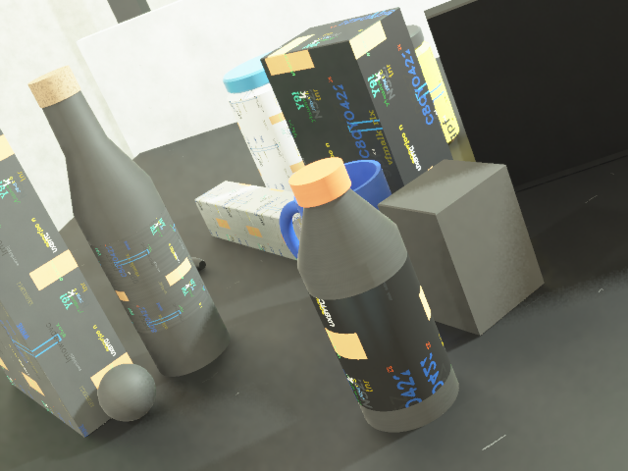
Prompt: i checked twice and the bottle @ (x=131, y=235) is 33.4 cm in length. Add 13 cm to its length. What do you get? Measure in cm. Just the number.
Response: 46.4

